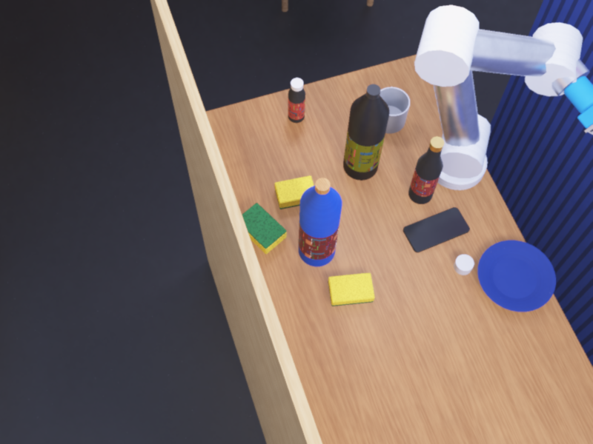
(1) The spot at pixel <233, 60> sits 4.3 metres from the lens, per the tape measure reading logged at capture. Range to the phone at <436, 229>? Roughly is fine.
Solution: 2.4 metres
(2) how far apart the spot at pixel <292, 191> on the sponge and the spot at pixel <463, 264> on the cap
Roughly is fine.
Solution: 0.6 metres
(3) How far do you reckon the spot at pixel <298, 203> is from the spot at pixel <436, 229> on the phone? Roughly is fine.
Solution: 0.5 metres
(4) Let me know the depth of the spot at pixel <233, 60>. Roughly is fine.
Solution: 4.3 metres
